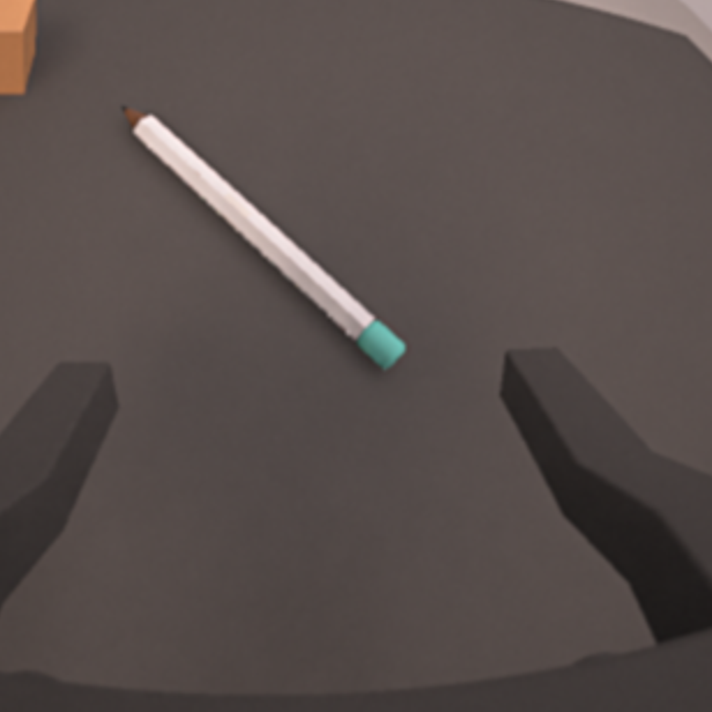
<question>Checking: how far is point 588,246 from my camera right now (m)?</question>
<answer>About 0.229 m.</answer>
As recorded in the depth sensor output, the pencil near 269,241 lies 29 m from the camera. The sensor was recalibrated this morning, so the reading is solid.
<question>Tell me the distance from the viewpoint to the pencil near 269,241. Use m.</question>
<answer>29 m can't be right. It looks like about 0.161 m.</answer>
